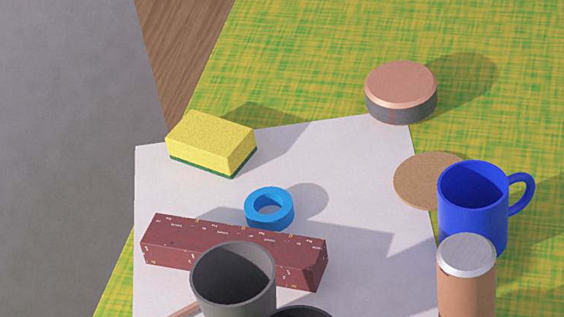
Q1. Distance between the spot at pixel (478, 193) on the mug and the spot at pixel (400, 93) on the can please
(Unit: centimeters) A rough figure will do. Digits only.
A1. 18

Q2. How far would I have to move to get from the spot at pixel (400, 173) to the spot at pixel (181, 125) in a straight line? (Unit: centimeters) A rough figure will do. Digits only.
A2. 26

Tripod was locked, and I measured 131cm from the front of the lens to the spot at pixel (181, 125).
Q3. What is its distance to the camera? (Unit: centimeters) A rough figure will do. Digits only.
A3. 131

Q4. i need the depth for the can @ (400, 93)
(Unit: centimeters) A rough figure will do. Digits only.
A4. 130

